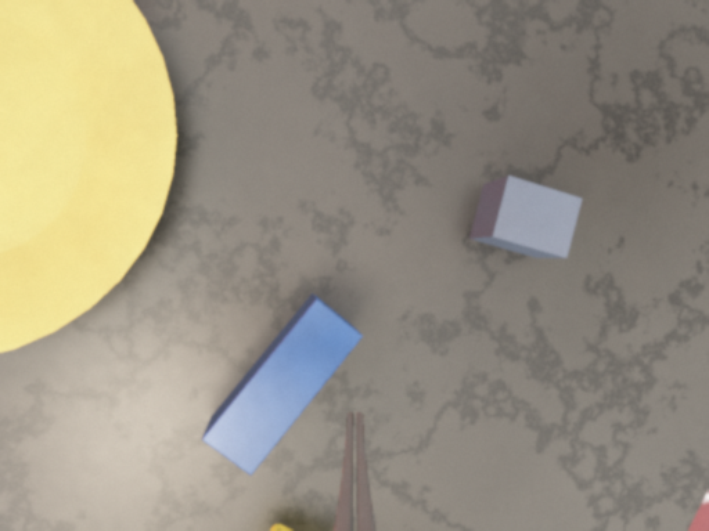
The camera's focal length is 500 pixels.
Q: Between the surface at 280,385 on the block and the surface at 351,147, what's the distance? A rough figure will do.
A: 14 cm.
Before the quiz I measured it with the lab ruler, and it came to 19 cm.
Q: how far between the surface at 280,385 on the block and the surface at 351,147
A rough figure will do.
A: 19 cm.
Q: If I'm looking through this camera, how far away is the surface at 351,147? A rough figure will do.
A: 39 cm.
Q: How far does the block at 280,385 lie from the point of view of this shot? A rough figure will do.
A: 34 cm.
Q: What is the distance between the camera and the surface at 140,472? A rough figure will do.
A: 38 cm.
